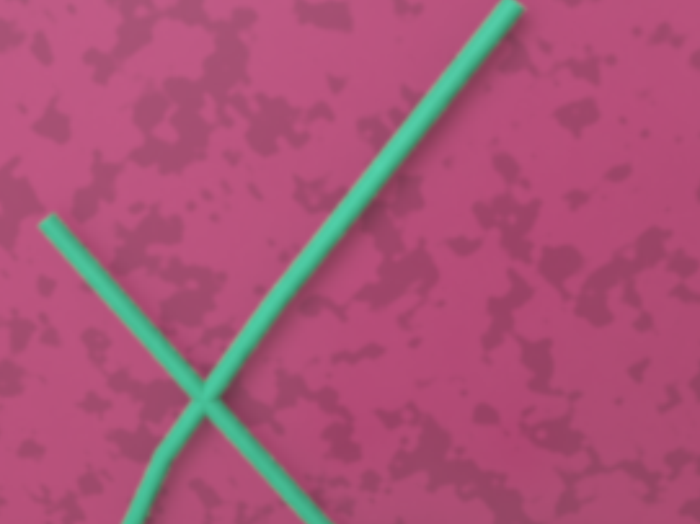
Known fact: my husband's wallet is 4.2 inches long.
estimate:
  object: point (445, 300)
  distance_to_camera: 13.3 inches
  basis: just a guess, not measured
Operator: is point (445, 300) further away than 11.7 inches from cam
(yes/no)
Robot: no
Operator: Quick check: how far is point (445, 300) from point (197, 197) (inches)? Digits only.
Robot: 1.6
